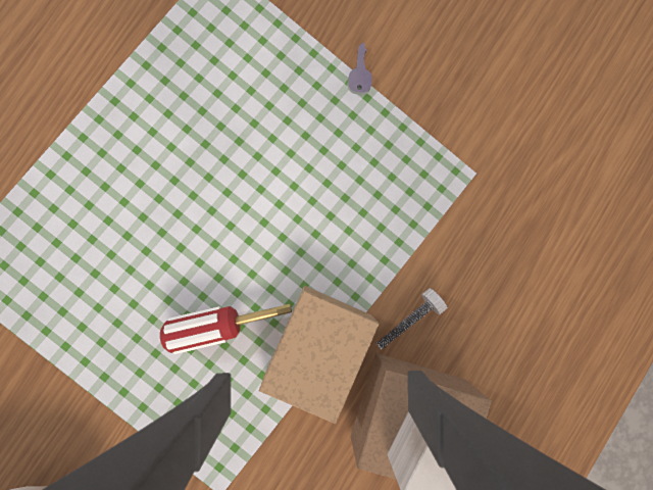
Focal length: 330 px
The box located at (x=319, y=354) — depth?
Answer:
0.216 metres.
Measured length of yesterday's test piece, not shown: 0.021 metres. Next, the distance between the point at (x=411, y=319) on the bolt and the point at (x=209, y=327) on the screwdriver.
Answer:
0.143 metres.
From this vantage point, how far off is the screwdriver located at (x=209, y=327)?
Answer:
0.222 metres.
